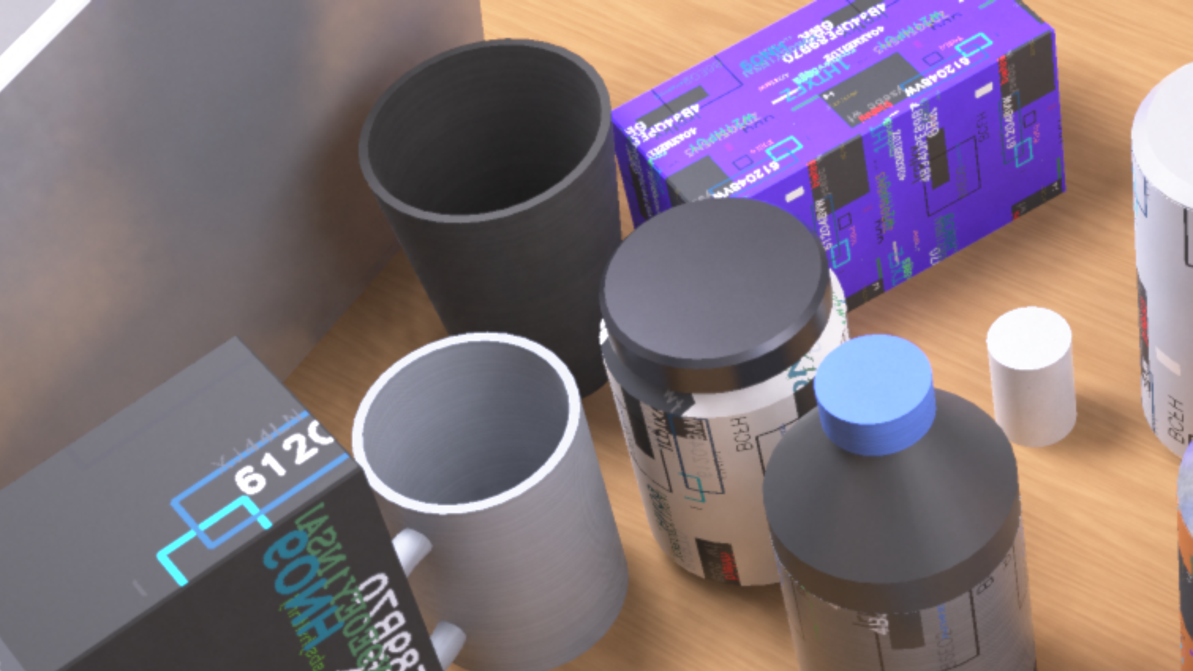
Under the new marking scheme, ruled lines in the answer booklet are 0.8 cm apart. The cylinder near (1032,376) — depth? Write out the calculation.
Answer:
Physical size ≈ 2.5 cm
Opposite edges: (991, 380), (1073, 374)
Apparent size = √((1073 − 991)² + (380 − 374)²) = 82 px
Focal length ≈ 2730 px
Distance from the camera = focal length × physical size ÷ apparent size = 2730 × 2.5 ÷ 82 = 83.2 cm
